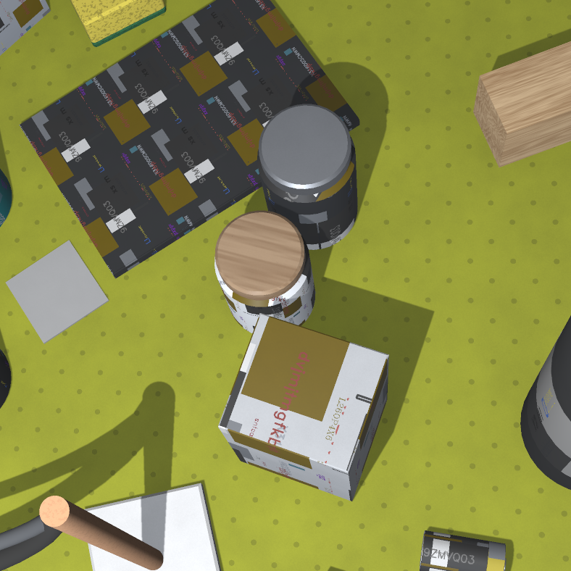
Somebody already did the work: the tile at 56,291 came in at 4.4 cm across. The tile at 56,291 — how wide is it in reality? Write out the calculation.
True size = 4.4 cm, as given
There's nothing to calculate: the width is 4.4 cm.
